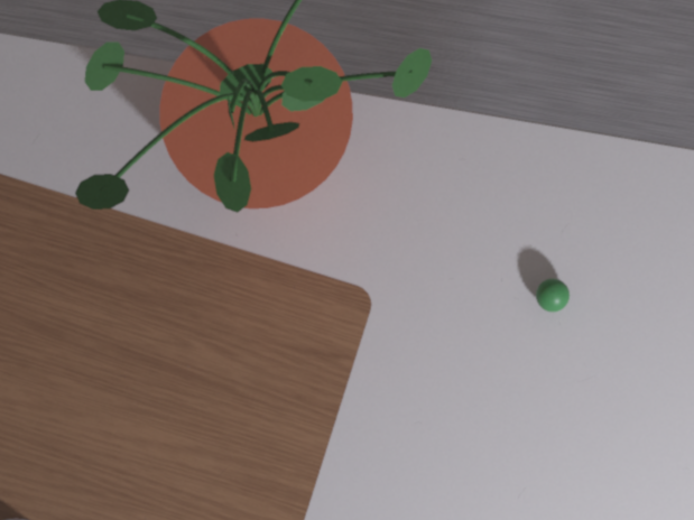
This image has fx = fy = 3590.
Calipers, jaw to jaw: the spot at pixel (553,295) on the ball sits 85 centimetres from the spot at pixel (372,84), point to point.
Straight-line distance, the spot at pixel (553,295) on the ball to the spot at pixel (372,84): 85 centimetres.
